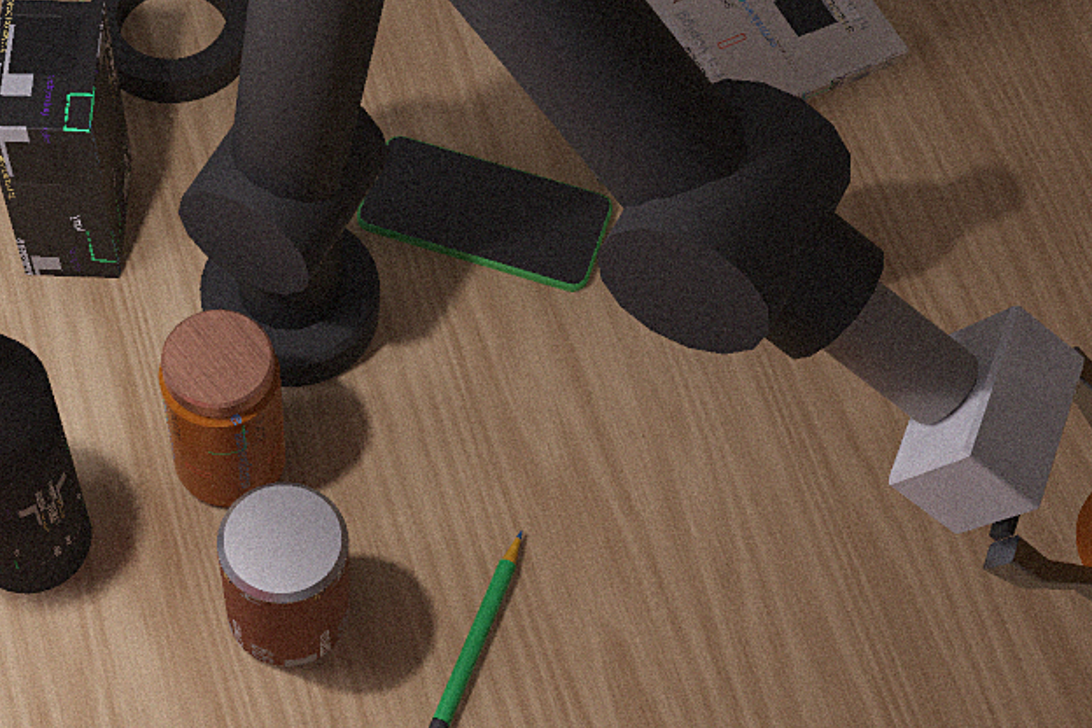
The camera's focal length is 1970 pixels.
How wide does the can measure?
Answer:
7 cm
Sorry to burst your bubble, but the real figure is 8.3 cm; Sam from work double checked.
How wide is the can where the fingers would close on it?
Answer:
8.3 cm
